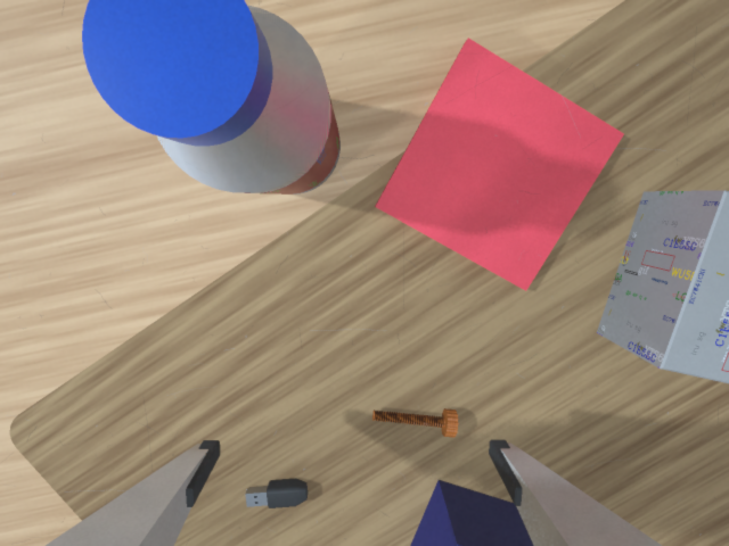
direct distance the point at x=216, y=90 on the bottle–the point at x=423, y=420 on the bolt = 8 inches
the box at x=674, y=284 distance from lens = 7 inches
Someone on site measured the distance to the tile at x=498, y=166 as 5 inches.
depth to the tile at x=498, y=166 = 5 inches
